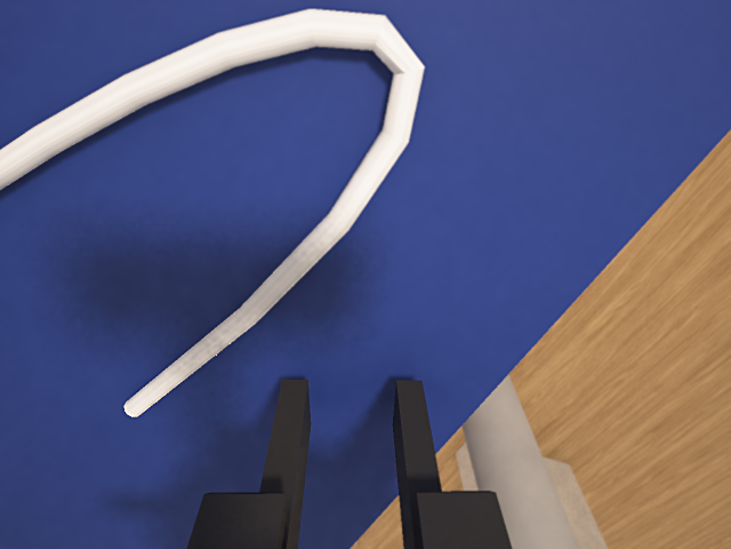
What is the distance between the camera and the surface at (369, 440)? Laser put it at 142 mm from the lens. 142 mm
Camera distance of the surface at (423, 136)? 87 mm
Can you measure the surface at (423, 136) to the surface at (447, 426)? 95 mm
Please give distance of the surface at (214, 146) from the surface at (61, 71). 29 mm
